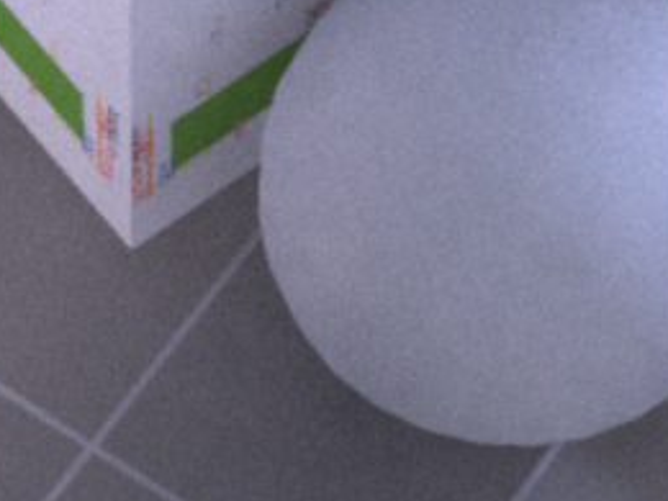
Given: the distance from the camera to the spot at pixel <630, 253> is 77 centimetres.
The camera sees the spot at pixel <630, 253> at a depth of 77 centimetres.
